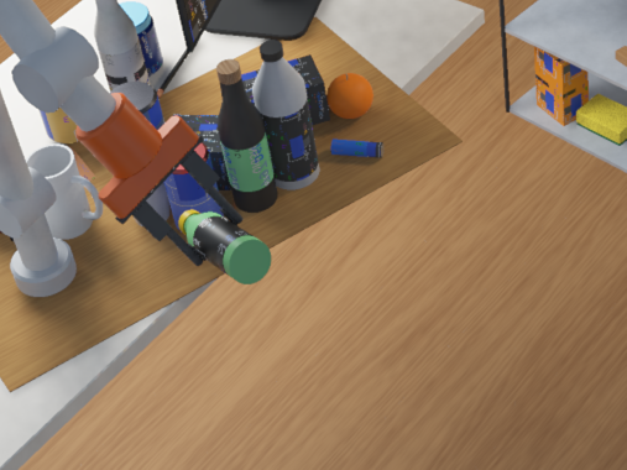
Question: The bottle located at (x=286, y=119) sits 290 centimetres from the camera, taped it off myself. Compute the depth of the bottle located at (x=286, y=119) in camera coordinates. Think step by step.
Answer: Distance ≈ 290.0 cm (from the question)
There's nothing to calculate: the depth is 290.0 cm.
